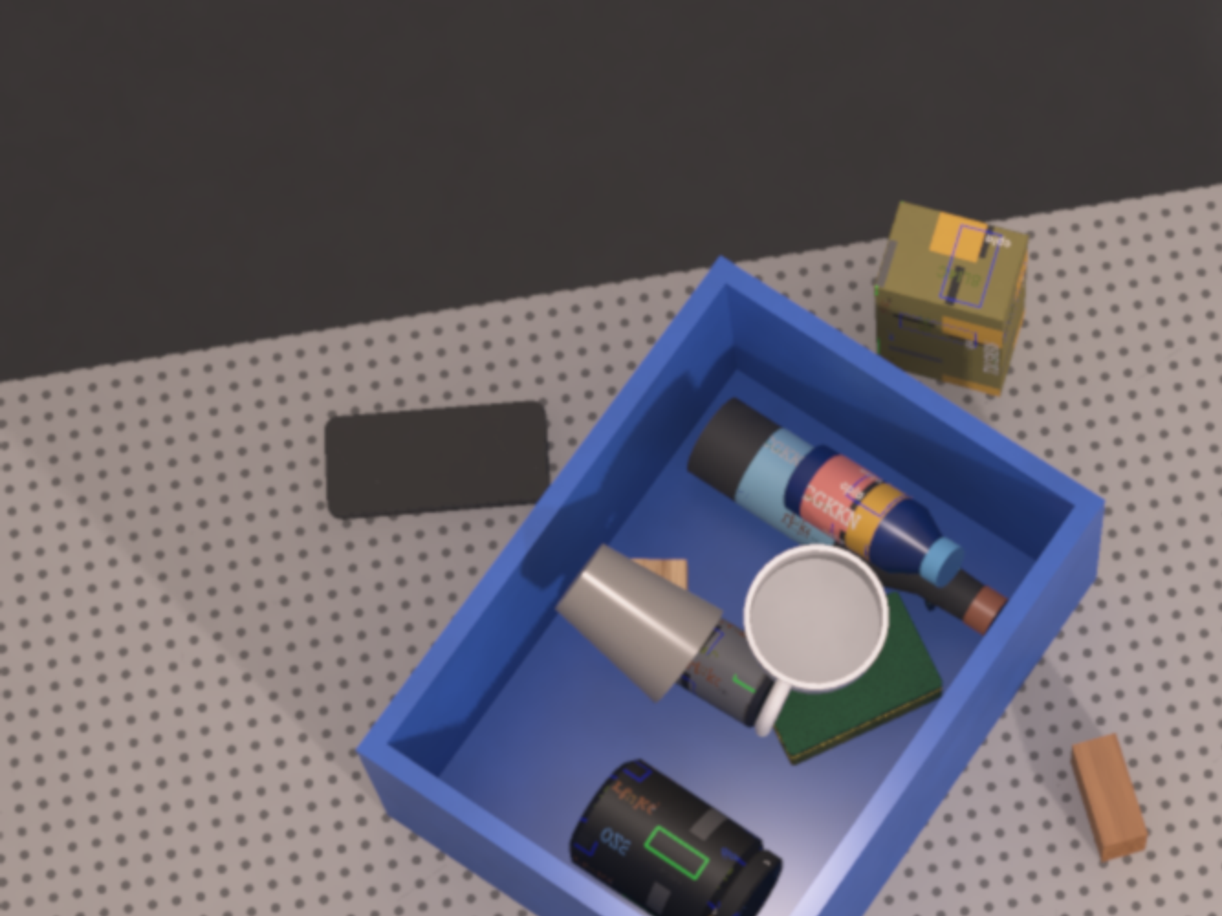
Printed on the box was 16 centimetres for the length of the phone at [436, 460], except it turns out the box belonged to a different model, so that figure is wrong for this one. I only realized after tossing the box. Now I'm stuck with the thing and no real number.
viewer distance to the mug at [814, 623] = 287 centimetres
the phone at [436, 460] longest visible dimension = 15 centimetres
